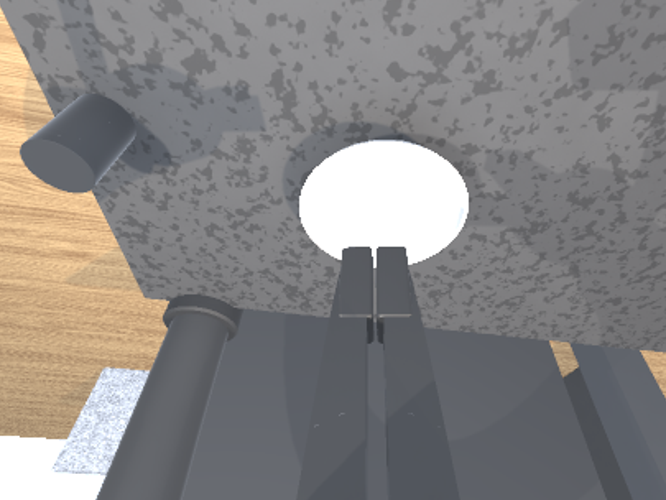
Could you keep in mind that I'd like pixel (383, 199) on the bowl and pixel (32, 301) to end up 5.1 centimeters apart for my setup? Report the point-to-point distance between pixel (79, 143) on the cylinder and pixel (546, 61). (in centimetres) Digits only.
29.4
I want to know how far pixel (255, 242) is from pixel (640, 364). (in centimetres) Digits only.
195.8
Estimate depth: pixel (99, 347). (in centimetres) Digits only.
232.6
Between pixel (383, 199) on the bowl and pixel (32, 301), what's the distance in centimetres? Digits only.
229.4
